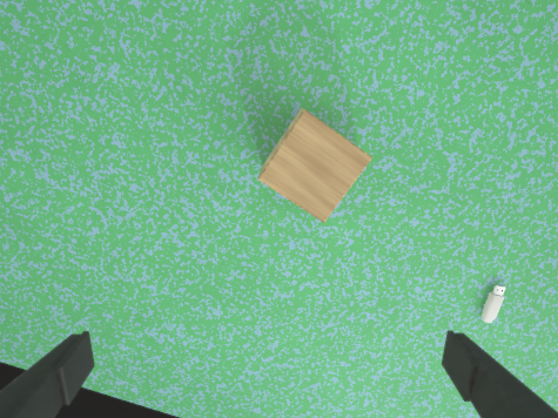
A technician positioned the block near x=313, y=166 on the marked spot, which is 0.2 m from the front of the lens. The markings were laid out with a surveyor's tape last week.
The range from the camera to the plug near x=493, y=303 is 0.265 m.
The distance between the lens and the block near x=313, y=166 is 0.2 m.
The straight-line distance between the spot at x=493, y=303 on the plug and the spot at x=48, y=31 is 0.345 m.
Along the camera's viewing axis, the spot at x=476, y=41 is 0.223 m out.
